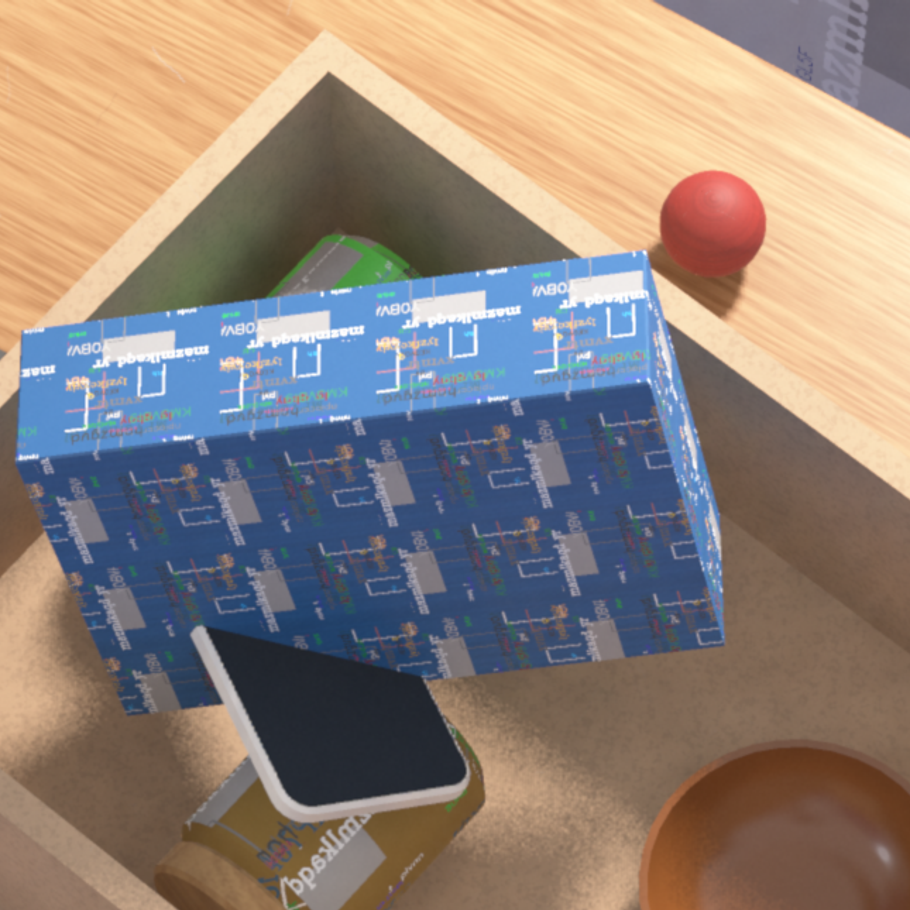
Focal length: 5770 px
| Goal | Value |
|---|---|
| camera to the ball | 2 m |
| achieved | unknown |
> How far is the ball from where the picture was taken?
Approximately 2.12 m
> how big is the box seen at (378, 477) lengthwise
Approximately 0.22 m
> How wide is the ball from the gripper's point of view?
Approximately 0.04 m
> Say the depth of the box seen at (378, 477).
Approximately 1.9 m
